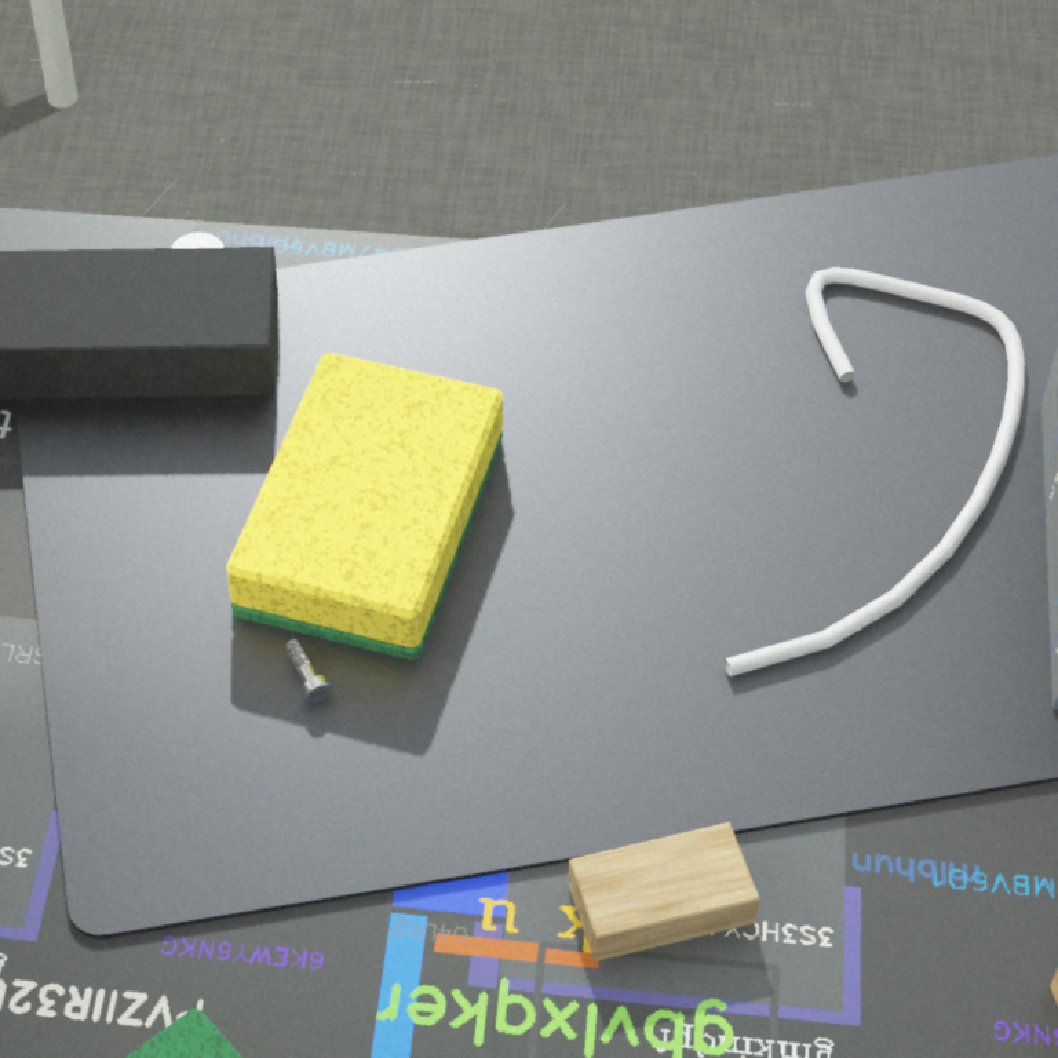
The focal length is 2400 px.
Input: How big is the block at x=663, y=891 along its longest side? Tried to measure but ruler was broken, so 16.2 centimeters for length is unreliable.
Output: 5.3 centimeters
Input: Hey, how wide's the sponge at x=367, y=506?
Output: 6.9 centimeters
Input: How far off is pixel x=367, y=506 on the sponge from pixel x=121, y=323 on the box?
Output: 12.1 centimeters
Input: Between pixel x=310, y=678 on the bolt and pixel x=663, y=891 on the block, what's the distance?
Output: 13.5 centimeters
